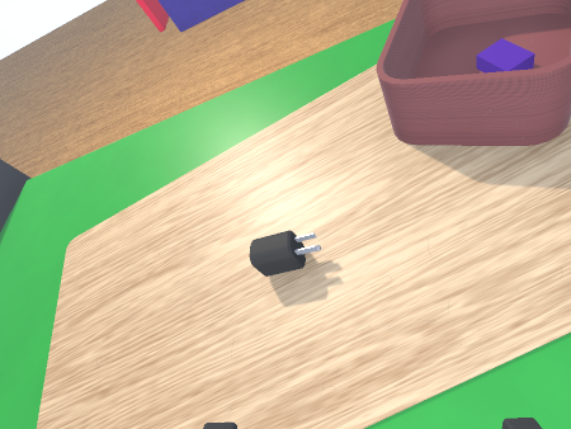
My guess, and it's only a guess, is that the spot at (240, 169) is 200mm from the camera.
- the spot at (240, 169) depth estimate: 439mm
